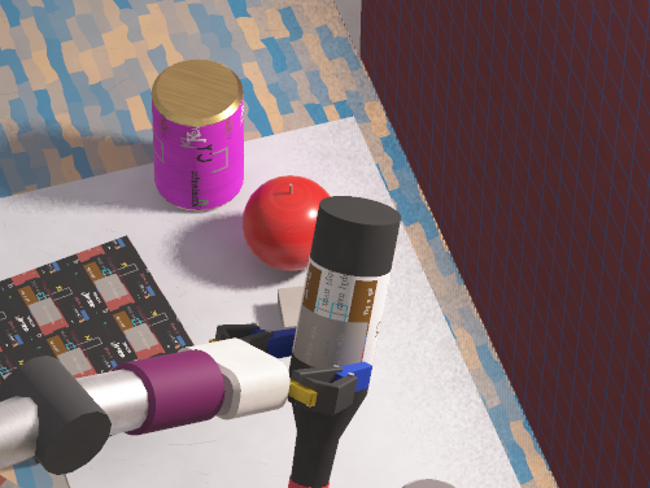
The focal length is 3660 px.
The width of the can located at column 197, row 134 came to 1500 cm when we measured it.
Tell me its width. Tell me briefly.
1500 cm can't be right. It looks like about 7 cm.
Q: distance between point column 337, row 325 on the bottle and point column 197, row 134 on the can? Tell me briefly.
roughly 34 cm
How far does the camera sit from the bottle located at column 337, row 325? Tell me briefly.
The depth is 264 cm.
